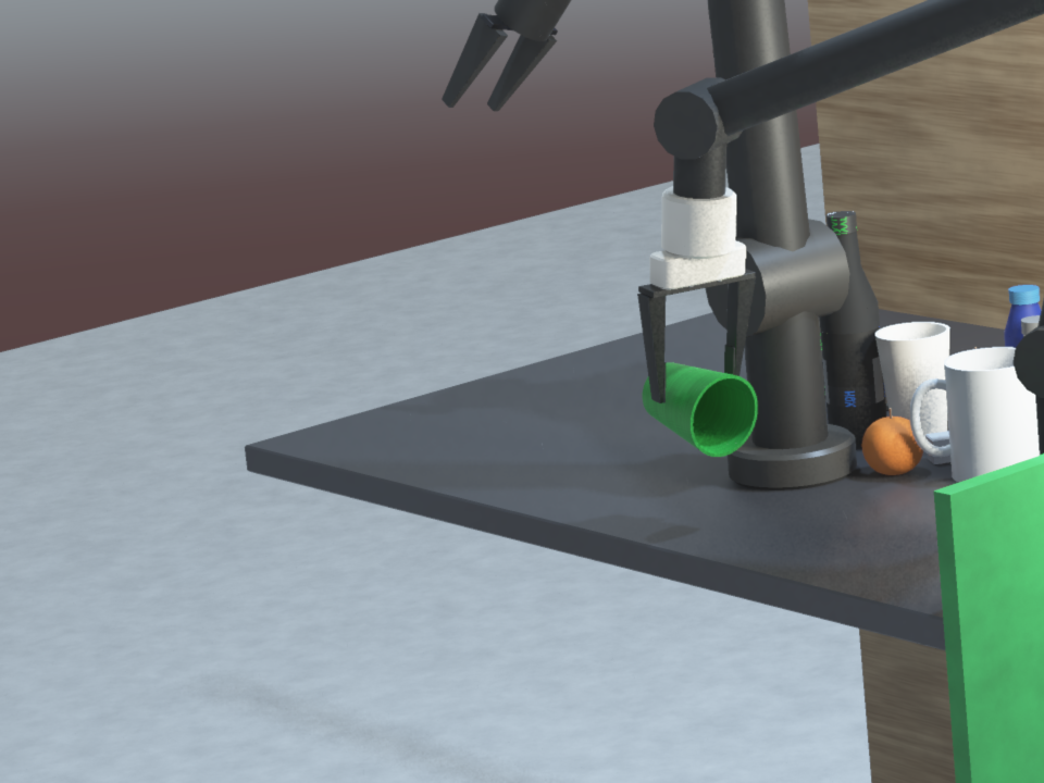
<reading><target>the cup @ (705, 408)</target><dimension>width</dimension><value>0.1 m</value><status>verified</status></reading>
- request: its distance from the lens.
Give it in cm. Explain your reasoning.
Physical size = 10.0 cm, as given
Edges: (665, 374), (750, 434)
Size in pixels = √((750 − 665)² + (434 − 374)²) = 104 px
Focal length ≈ 3830 px
Distance = focal length × physical size / size in pixels = 3830 × 10.0 / 104 = 368.3 cm
